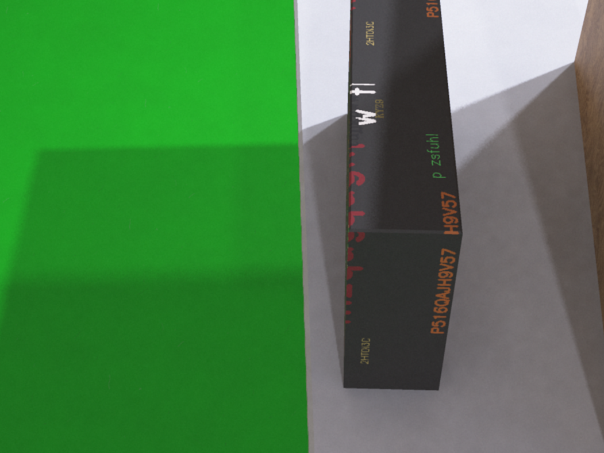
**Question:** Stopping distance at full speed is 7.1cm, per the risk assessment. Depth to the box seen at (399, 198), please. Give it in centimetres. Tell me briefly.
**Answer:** 34.2 centimetres from the camera.

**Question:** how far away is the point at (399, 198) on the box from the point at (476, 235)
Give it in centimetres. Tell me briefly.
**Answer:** ~12.3 centimetres

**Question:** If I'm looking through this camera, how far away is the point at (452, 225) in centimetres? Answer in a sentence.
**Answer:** That's 33.3 centimetres.

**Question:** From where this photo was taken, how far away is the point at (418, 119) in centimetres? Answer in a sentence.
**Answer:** The depth is 37 centimetres.

